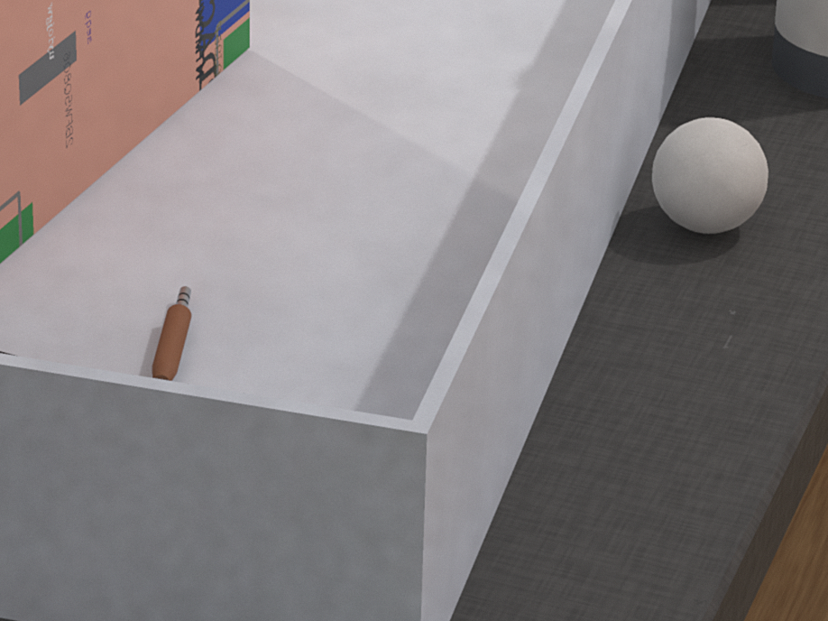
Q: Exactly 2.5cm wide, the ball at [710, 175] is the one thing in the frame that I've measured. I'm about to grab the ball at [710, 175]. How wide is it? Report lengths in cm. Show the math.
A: True size ≈ 2.5 cm (given)
So the width is 2.5 cm.
